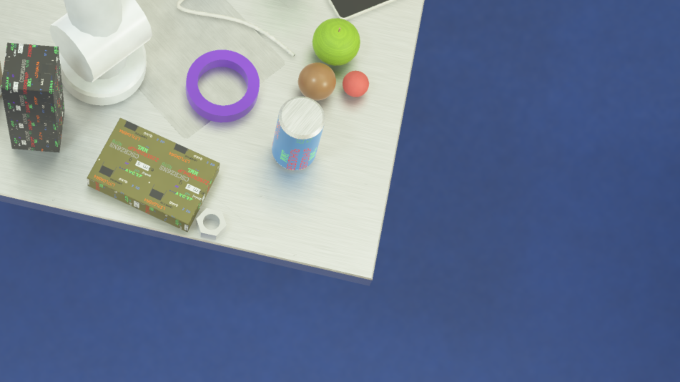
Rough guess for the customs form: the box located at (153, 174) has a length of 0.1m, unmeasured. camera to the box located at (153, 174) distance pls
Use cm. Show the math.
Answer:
Actual span ≈ 16.6 cm
Endpoints: (102, 150), (205, 198)
Span in pixels = sqrt((205 - 102)^2 + (198 - 150)^2) = 114 px
Focal length ≈ 1510 px
Distance from the camera = focal length * actual span / span in pixels = 1510 * 16.6 / 114 = 219.9 cm
